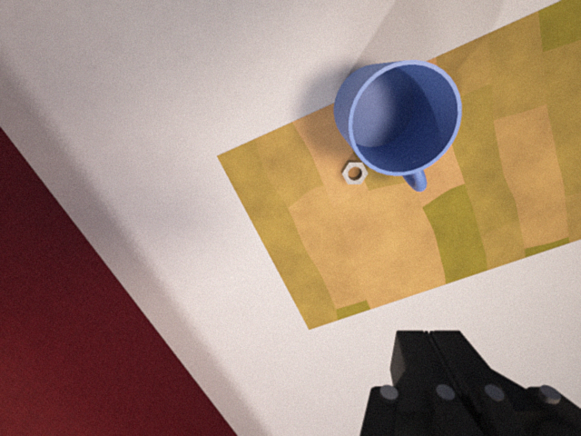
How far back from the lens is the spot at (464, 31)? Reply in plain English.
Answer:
Approximately 13.2 in.
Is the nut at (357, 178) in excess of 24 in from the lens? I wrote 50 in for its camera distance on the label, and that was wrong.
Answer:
No.
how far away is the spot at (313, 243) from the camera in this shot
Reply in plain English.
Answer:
I'd estimate 17 in.
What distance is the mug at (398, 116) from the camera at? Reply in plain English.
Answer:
Depth: 14.3 in.
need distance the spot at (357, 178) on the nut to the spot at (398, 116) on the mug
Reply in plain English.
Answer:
Around 3.2 in, point to point.
